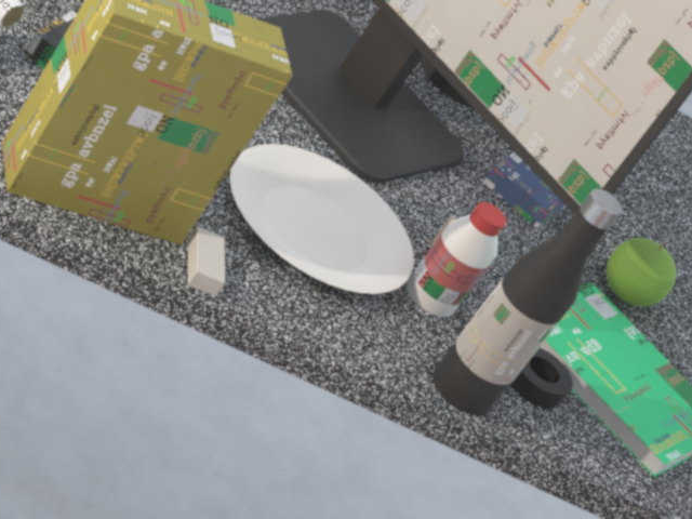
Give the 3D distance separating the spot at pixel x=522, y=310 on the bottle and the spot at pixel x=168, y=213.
0.31 m
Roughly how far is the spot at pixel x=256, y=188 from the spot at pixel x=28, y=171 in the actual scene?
0.26 m
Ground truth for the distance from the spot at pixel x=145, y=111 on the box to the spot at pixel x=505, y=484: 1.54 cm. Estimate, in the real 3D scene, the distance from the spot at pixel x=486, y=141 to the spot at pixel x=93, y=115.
0.62 m
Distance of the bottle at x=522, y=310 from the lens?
2.18 m
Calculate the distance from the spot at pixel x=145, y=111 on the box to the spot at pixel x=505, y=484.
Roughly 1.54 m. The 1.54 cm figure must have the wrong number or unit.
